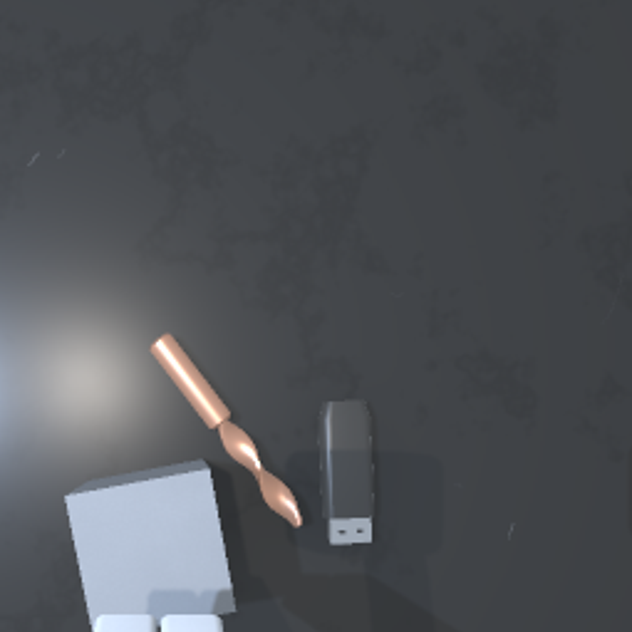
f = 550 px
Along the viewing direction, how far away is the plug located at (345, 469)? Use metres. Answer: Somewhere near 0.188 metres.
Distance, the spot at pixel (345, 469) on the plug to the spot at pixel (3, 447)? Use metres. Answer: Close to 0.12 metres.
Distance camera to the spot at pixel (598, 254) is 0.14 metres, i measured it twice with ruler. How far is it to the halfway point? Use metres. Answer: That comes to 0.07 metres.
